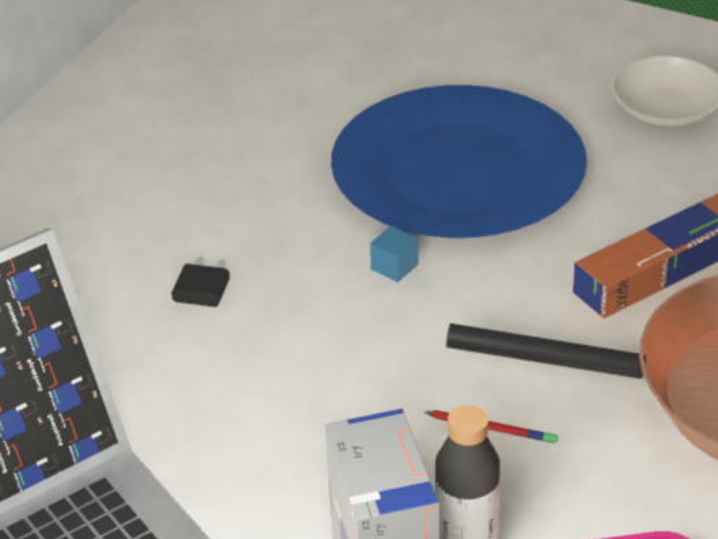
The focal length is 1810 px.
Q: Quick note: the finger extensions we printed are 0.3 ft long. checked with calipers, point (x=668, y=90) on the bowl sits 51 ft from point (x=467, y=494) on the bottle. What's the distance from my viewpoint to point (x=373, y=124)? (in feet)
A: 6.2 ft
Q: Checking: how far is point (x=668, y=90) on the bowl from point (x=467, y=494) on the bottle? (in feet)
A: It looks closer to 2.3 ft, so I'd double-check that 51 ft.
